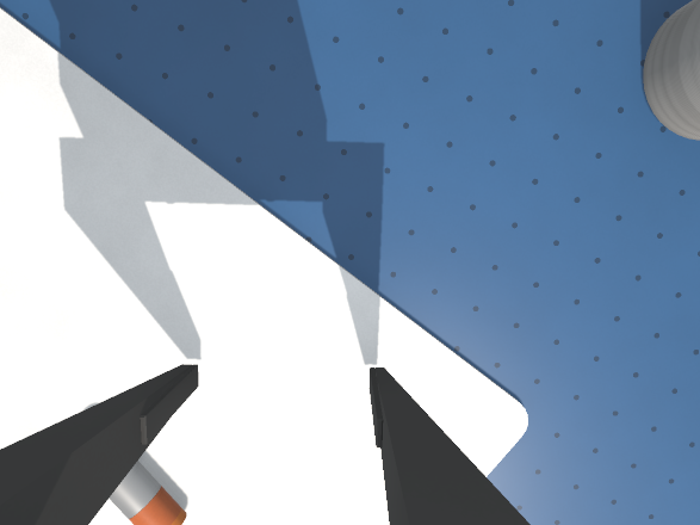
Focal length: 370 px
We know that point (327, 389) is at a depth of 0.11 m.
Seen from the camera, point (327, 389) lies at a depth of 0.11 m.
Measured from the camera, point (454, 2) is 0.099 m away.
